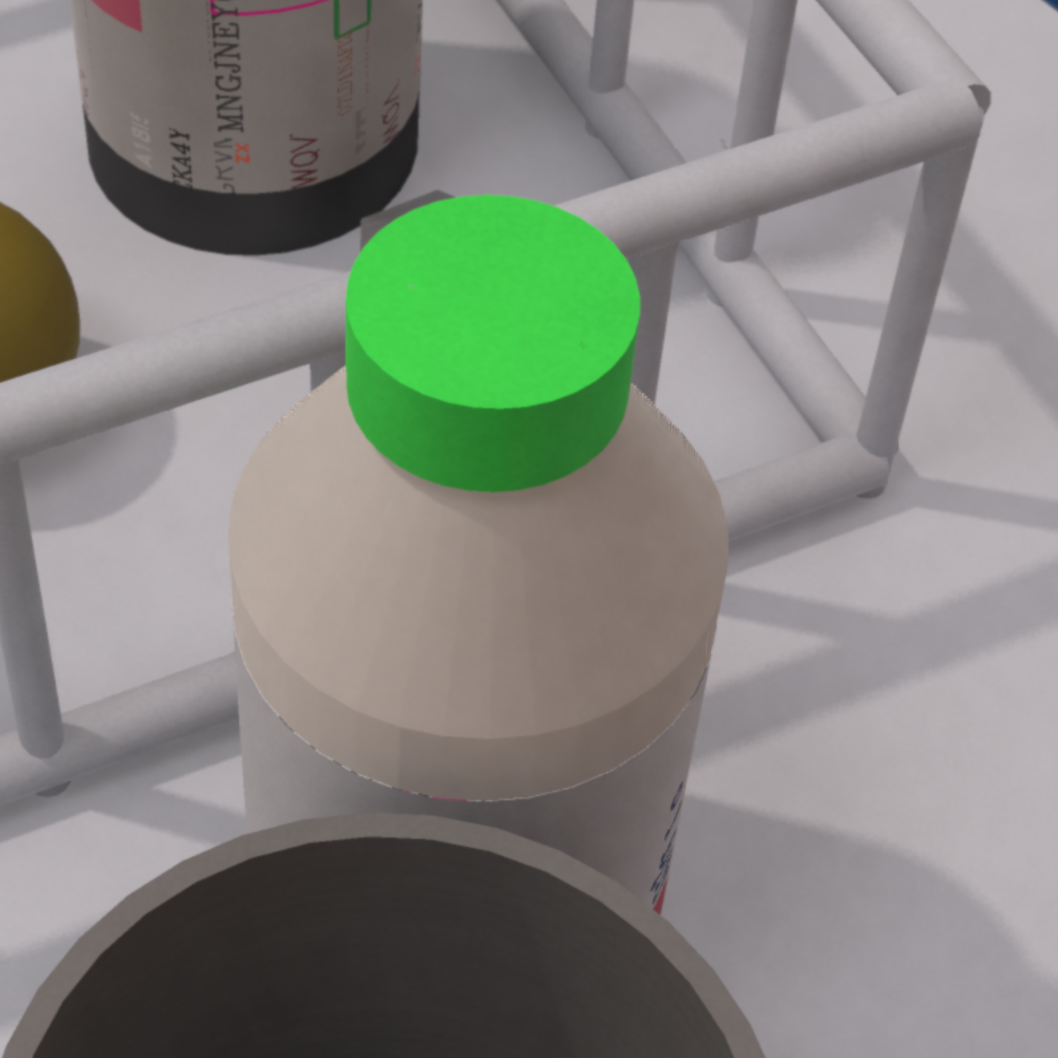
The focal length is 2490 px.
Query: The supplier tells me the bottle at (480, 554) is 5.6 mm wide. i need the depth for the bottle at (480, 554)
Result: Roughly 25.9 centimeters
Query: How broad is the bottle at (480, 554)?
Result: About 5.6 centimeters, going by the photo. Is 5.6 mm a typo?
